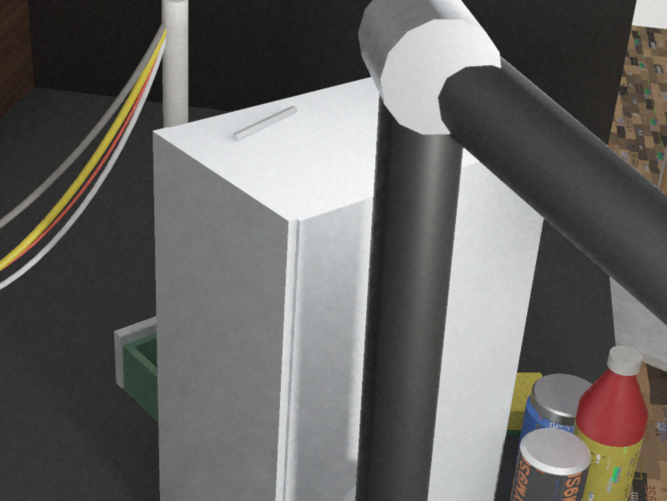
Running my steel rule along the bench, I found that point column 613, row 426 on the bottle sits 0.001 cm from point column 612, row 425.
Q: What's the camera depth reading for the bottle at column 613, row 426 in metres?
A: 1.051 metres
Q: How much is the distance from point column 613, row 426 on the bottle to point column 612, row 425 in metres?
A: 0.001 cm can't be right. It looks like about 0.001 metres.
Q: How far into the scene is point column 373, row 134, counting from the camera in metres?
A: 0.91 metres
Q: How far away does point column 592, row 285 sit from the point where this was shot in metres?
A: 1.553 metres
